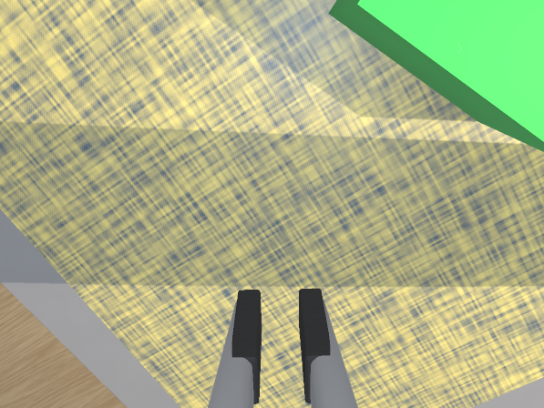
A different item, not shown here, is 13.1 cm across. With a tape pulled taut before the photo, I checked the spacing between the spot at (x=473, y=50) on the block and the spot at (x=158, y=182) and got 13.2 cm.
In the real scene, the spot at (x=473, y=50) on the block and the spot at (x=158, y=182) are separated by 13.2 cm, point to point.
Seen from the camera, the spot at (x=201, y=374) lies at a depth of 23.2 cm.
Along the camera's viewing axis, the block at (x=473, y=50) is 11.1 cm out.
